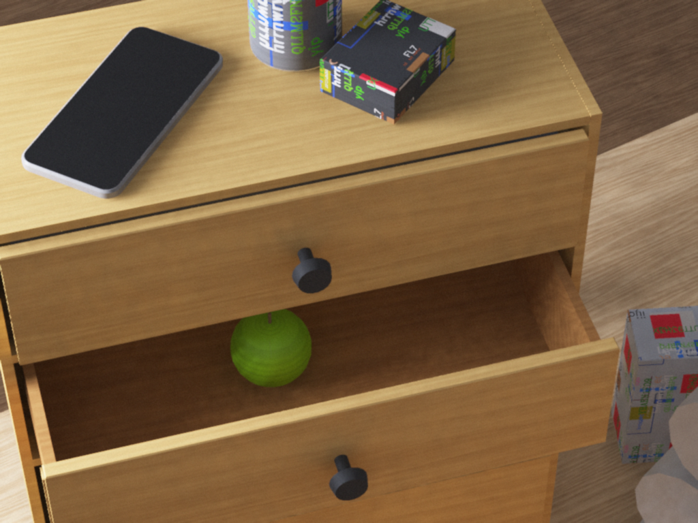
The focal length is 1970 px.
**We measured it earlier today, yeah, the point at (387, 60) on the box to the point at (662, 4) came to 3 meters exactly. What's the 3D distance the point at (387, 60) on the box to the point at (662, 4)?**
3 meters

